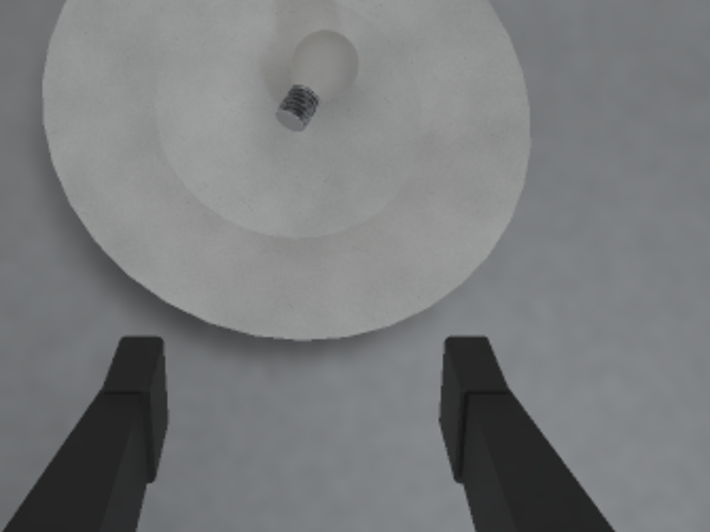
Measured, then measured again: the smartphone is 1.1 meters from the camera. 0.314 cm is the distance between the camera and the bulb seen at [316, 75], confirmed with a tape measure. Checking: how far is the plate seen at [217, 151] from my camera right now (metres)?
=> roughly 0.32 meters
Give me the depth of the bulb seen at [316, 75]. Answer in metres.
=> That 0.314 cm doesn't fit this picture. I'd estimate 0.314 meters.
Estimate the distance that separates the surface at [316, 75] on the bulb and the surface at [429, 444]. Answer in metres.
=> roughly 0.132 meters
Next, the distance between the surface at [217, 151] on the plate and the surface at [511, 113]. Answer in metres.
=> roughly 0.109 meters
